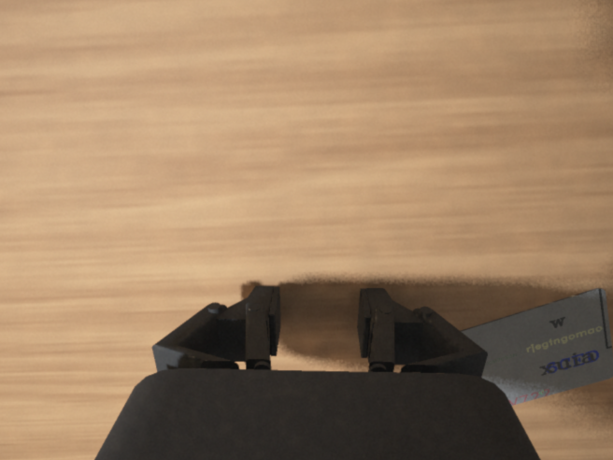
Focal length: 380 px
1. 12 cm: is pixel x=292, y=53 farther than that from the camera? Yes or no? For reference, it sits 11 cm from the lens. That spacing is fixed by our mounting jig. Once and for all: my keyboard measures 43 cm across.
No
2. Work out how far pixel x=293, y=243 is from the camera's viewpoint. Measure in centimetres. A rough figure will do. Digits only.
13
